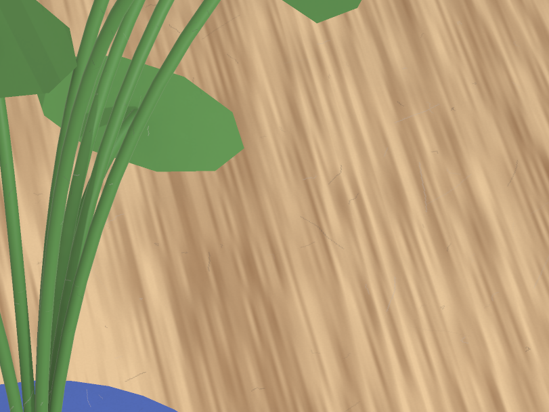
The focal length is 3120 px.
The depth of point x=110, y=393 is 104 cm.
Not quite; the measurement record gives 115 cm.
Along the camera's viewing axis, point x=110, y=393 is 115 cm out.
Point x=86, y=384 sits 115 cm from the camera.
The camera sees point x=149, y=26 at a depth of 100 cm.
